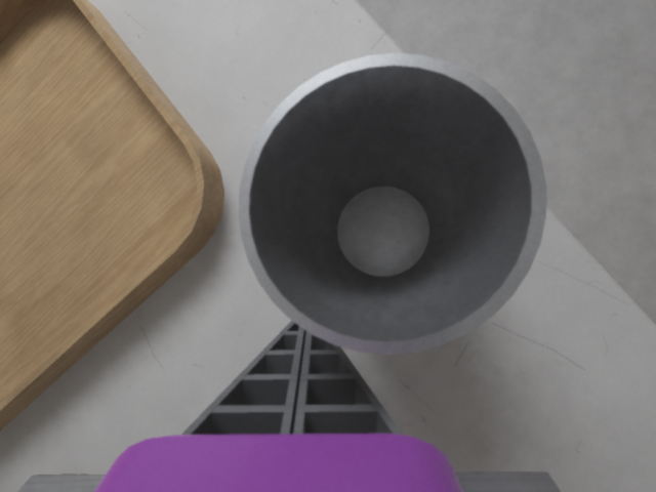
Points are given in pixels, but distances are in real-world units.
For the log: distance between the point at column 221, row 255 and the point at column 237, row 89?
94 mm.
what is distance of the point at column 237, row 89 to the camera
173 mm.
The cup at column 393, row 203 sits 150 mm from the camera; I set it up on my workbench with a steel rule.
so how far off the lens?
150 mm.
